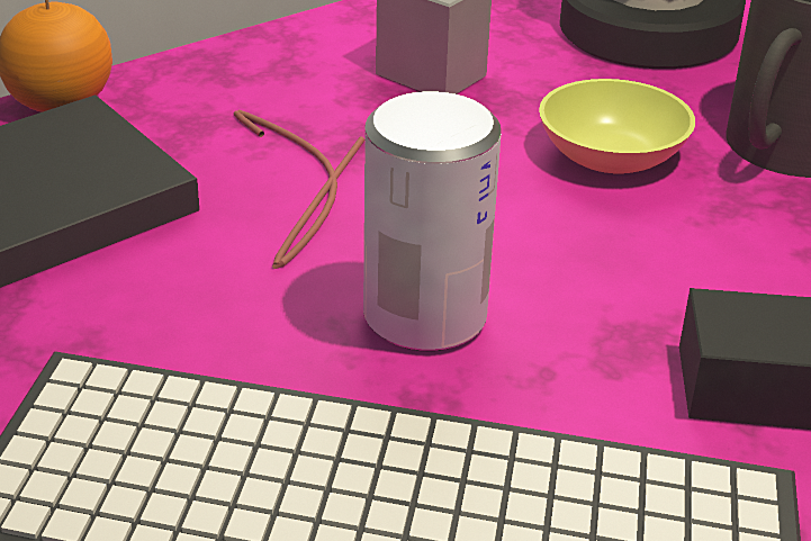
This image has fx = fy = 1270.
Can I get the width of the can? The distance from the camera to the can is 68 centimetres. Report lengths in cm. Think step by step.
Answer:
Depth = 68.0 cm (given)
Edge pixels: (365, 216), (493, 226)
Size in the image = √((493 − 365)² + (226 − 216)²) = 128 px
Actual size = depth × size in the image / focal length = 68.0 × 128 / 1270 = 6.9 cm
